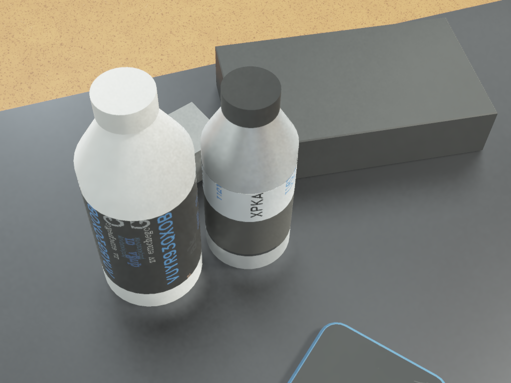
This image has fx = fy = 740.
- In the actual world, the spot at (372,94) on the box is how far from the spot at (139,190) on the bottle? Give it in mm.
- Around 202 millimetres.
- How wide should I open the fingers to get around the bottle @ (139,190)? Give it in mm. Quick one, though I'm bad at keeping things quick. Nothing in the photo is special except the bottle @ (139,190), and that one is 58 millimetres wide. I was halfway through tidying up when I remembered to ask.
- It's 58 millimetres.
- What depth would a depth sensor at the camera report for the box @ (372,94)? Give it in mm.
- The camera is 490 millimetres from the box @ (372,94).
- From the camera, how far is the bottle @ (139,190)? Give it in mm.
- 350 millimetres.
